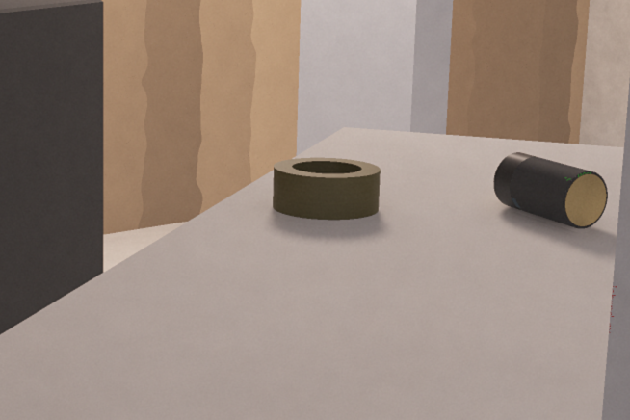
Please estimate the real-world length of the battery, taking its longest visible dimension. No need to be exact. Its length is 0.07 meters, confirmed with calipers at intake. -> 0.07 meters
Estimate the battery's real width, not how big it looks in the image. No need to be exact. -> 0.03 meters
